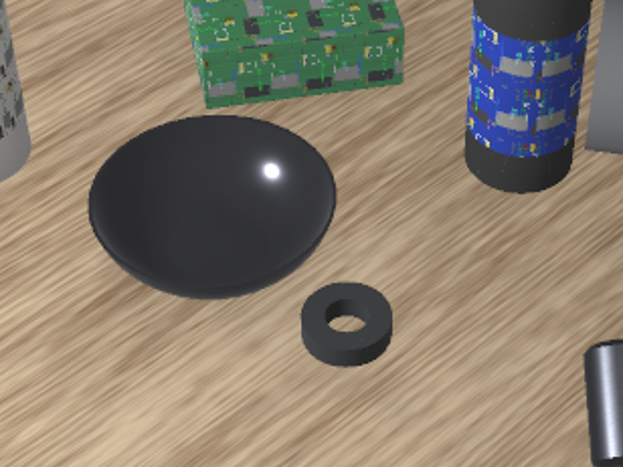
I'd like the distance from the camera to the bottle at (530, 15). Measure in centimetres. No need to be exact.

Approx. 120 cm

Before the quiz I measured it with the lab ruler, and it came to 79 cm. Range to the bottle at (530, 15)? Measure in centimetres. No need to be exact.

79 cm

